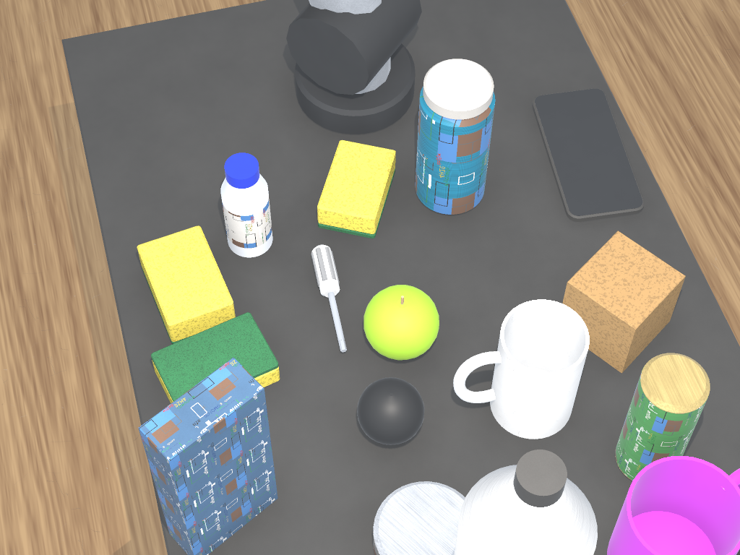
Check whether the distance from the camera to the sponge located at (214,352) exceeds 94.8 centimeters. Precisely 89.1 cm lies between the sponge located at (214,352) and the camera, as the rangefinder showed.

No

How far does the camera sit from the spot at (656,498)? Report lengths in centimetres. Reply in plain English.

The range from the camera to the spot at (656,498) is 83.3 centimeters.

